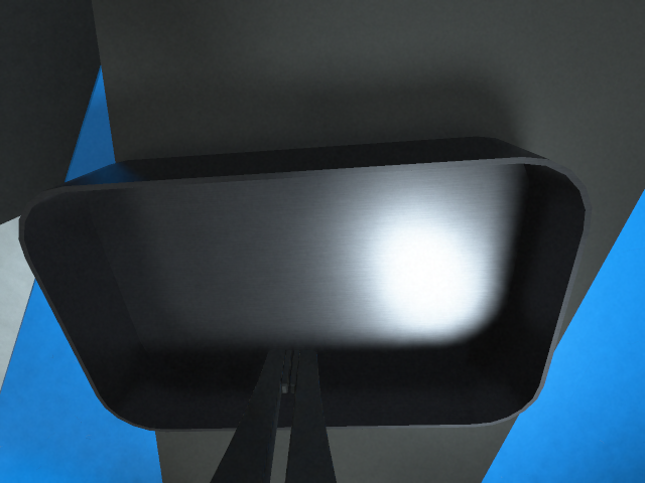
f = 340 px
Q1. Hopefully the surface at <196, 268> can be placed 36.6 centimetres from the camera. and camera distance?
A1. 21.7 centimetres.

